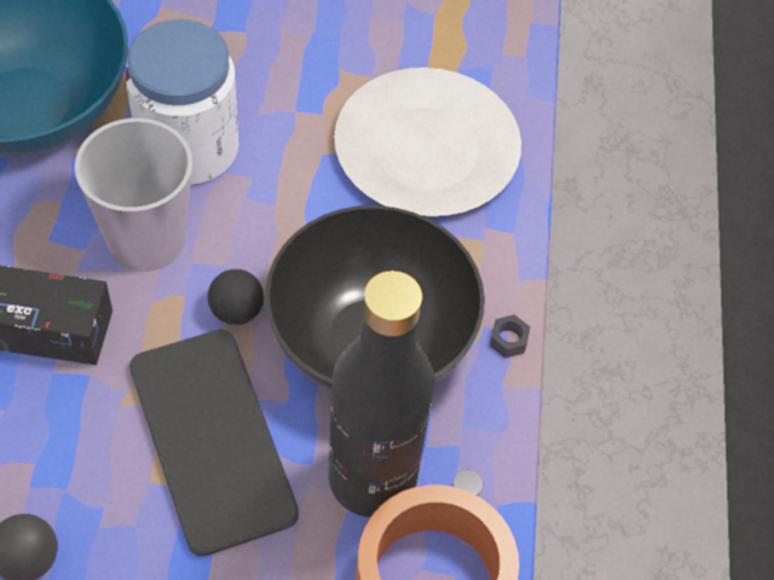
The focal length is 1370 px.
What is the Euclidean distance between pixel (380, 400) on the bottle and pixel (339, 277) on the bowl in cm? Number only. 22.5
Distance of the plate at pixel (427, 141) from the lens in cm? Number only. 106.7
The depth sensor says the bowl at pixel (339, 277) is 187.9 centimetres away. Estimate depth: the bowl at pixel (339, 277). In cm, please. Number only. 187.9
